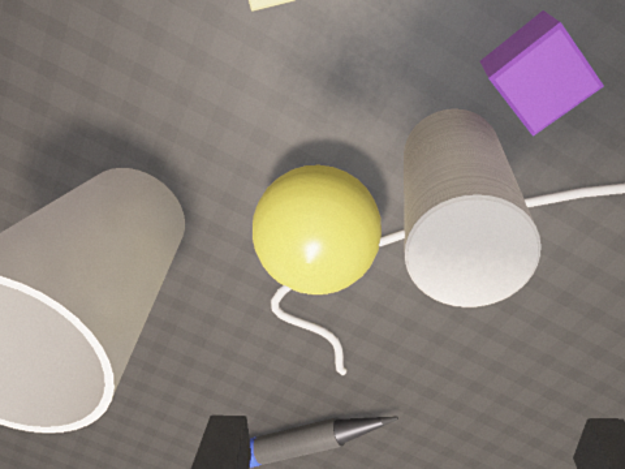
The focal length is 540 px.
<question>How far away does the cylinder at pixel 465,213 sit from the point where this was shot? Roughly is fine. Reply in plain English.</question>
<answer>Estimated at 0.16 meters.</answer>
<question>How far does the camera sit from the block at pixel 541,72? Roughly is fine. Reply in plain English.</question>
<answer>Looks like 0.19 meters.</answer>
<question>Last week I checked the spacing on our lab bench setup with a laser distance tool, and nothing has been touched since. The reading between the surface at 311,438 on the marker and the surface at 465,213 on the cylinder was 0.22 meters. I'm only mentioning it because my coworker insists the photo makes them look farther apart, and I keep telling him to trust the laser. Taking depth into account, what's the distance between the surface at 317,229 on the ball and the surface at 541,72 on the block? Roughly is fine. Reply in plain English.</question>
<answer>0.1 meters</answer>
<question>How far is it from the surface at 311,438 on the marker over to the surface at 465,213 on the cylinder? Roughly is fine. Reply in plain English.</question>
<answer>It comes to 0.22 meters.</answer>
